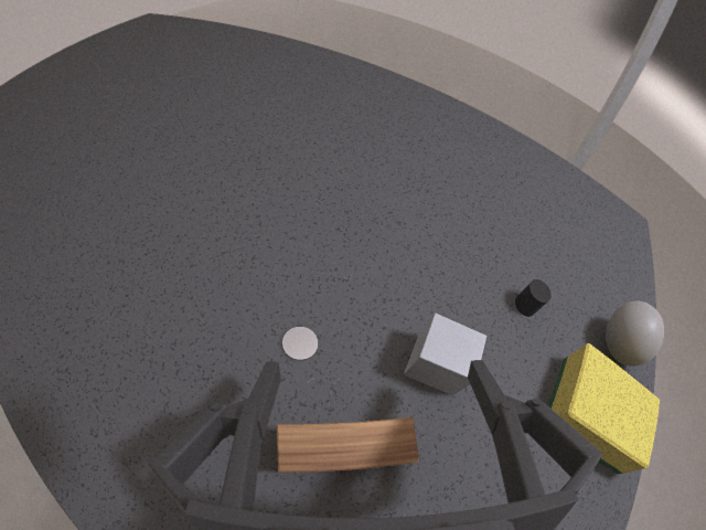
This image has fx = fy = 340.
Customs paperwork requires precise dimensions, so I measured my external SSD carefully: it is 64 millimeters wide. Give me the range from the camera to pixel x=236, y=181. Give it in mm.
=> I'd estimate 302 millimeters.
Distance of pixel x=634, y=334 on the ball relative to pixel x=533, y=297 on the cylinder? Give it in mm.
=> I get 101 millimeters.
